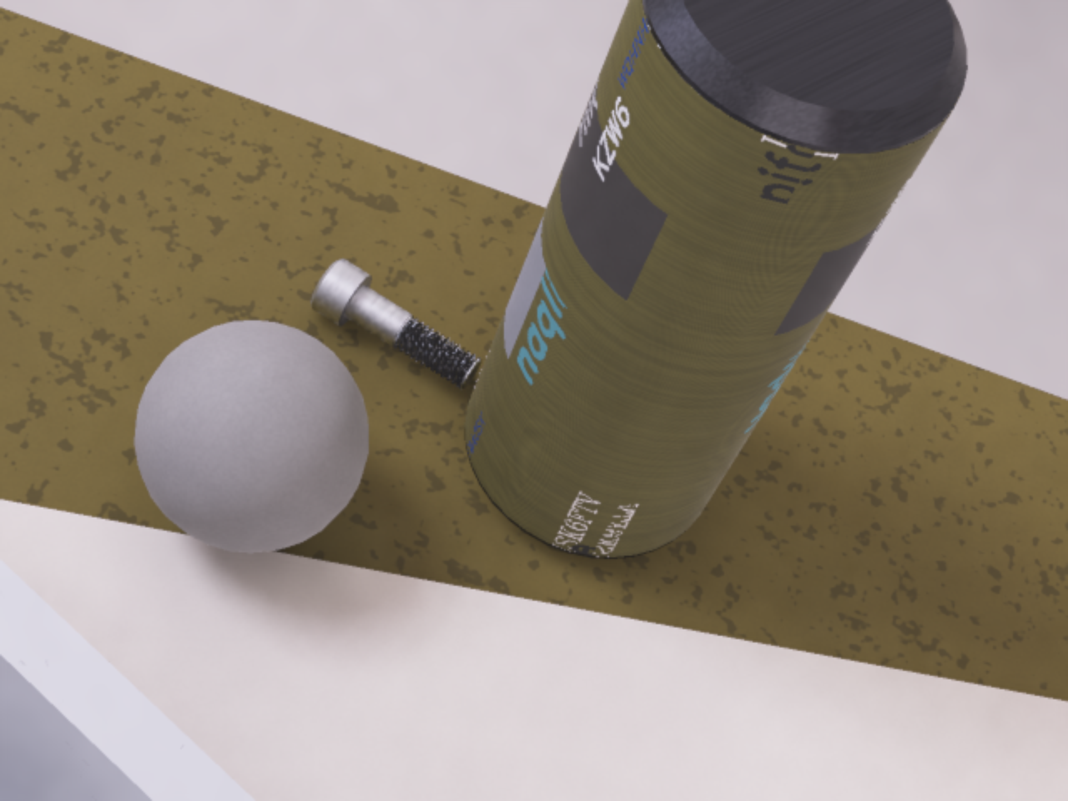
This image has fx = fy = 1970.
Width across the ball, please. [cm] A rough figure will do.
The ball: about 4 cm.

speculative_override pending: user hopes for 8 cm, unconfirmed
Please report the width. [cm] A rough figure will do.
About 4 cm across.

